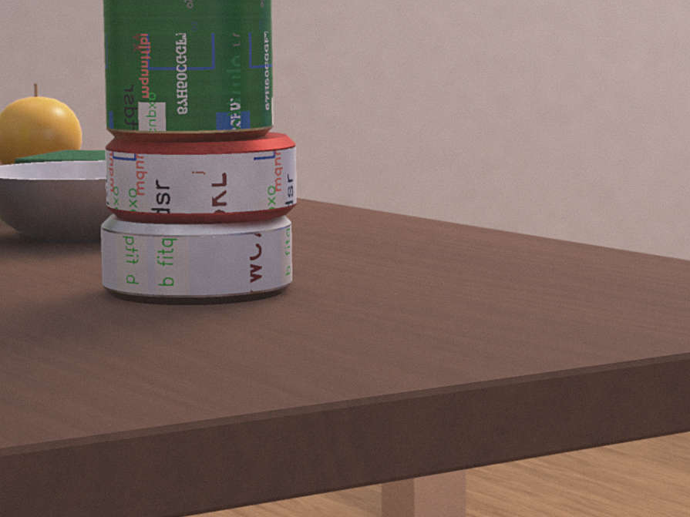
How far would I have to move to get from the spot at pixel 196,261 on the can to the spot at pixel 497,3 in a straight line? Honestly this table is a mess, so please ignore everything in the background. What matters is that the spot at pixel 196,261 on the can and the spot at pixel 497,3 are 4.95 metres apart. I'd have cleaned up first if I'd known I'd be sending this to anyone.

4.95 metres

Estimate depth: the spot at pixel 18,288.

1.162 metres

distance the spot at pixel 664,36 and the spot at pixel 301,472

5.124 metres

